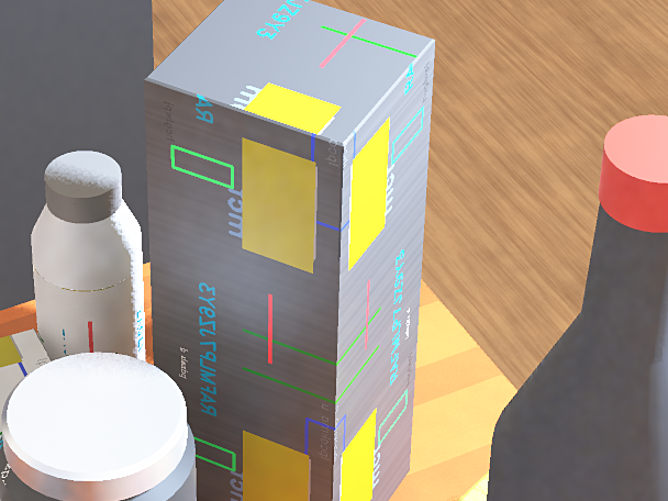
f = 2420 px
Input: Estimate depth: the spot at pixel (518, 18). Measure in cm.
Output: 263
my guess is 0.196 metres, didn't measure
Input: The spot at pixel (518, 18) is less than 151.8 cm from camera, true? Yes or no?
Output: No.
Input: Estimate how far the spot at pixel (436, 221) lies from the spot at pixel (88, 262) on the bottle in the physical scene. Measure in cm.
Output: 141.8
